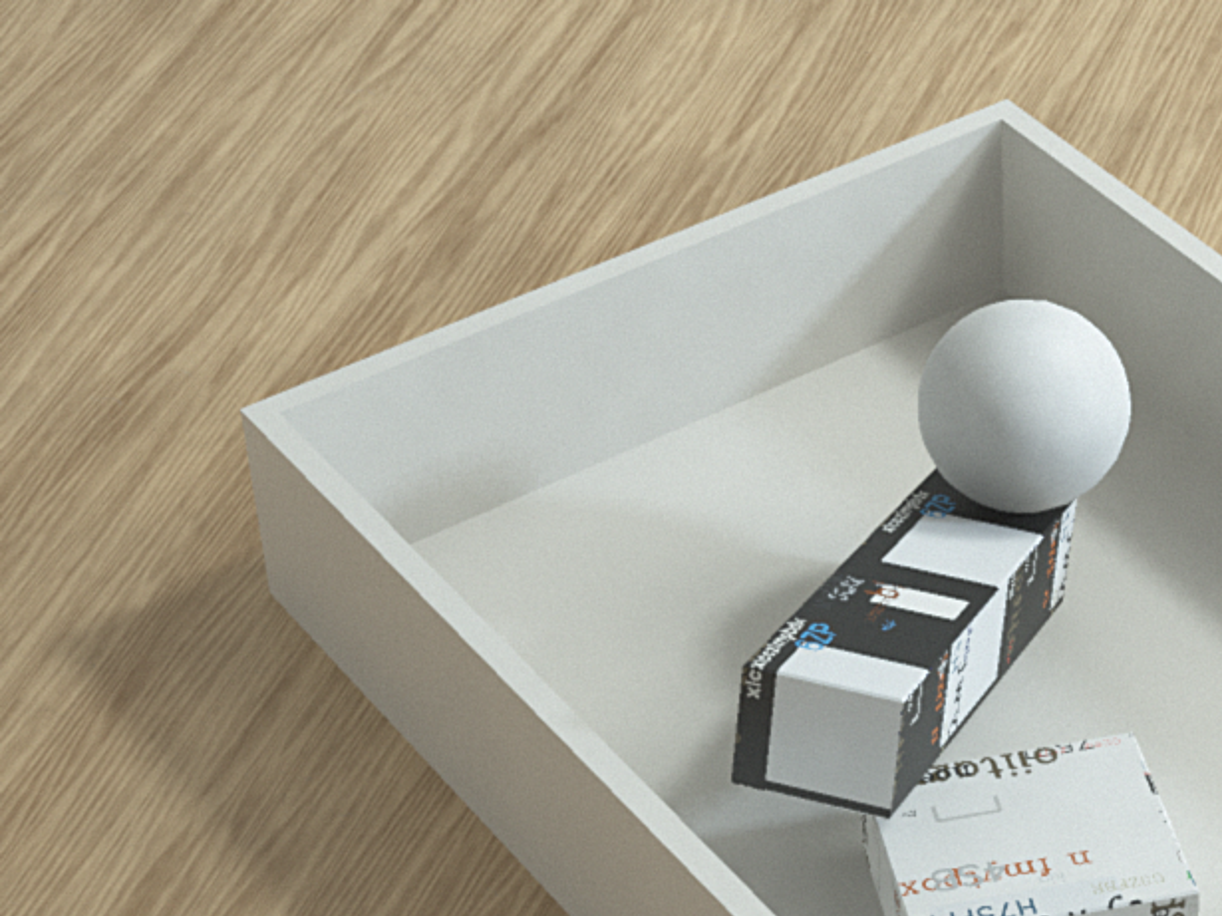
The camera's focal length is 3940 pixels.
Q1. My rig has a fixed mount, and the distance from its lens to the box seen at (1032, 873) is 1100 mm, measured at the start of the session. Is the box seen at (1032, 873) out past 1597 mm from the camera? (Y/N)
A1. N

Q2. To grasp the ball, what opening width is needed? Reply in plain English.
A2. 63 mm wide.

